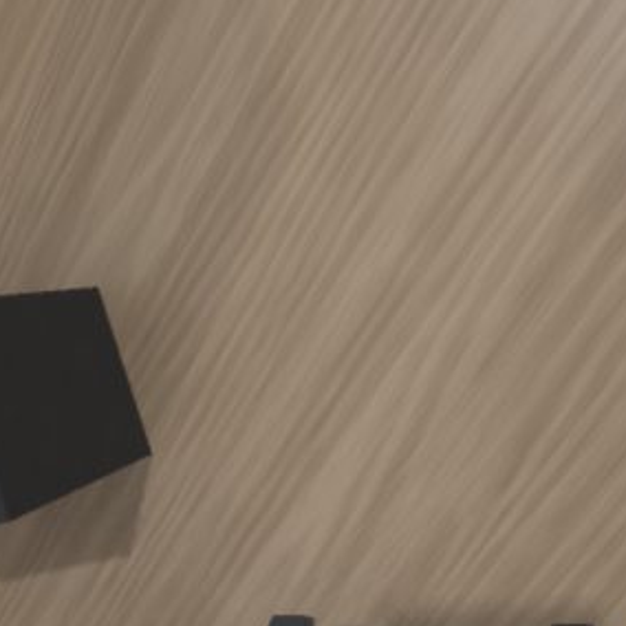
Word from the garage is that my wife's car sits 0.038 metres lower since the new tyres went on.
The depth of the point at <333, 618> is 0.178 metres.
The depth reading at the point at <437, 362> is 0.16 metres.
